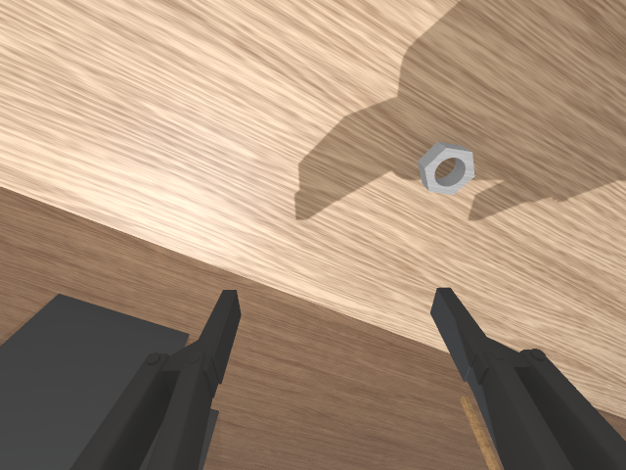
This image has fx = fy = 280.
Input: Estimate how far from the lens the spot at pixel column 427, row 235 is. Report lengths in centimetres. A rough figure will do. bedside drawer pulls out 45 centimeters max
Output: Around 20 centimeters.
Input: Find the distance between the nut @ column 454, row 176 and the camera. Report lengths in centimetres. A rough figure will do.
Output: Around 17 centimeters.
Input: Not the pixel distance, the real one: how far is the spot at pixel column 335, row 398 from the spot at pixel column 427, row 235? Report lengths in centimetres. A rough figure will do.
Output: Around 198 centimeters.
